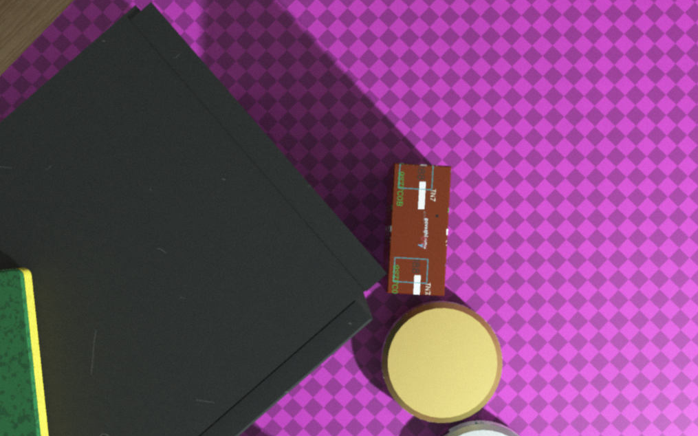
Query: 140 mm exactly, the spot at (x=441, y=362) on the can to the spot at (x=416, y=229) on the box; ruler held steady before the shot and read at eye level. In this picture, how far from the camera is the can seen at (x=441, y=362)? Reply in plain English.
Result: The distance from the camera to the can seen at (x=441, y=362) is 1298 mm.
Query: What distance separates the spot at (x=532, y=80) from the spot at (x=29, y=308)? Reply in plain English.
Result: Measured in 3D, the distance from the spot at (x=532, y=80) to the spot at (x=29, y=308) is 609 mm.
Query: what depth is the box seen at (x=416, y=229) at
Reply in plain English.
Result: The box seen at (x=416, y=229) has a depth from the camera of 1187 mm.
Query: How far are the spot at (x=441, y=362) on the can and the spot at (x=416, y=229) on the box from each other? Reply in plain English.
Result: The 3D distance between the spot at (x=441, y=362) on the can and the spot at (x=416, y=229) on the box comes to 140 mm.
